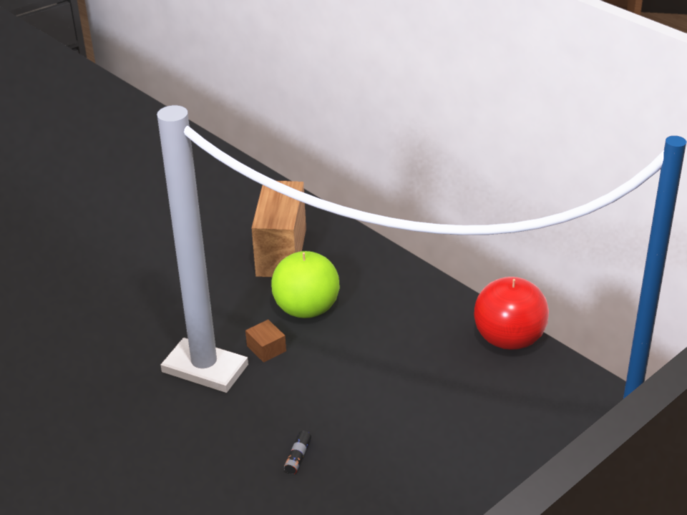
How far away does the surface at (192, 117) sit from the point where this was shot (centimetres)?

253.6 cm

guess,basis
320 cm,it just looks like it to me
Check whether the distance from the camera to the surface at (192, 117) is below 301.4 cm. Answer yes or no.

yes

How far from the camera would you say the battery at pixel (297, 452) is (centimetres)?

126.9 cm

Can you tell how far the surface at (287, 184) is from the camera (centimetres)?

154.8 cm

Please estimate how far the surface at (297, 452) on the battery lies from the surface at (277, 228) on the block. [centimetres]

31.6 cm

